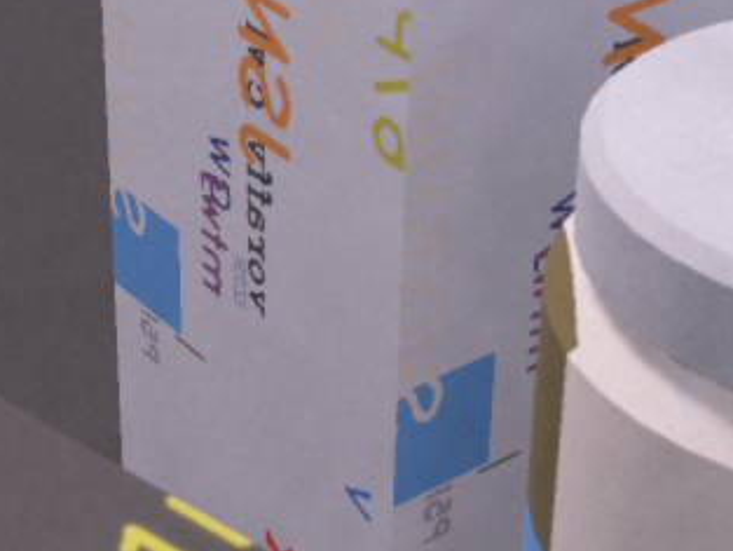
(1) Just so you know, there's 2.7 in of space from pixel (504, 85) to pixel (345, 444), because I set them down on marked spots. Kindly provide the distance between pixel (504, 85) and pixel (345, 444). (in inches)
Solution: 2.7 in
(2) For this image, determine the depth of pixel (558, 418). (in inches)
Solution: 10.8 in
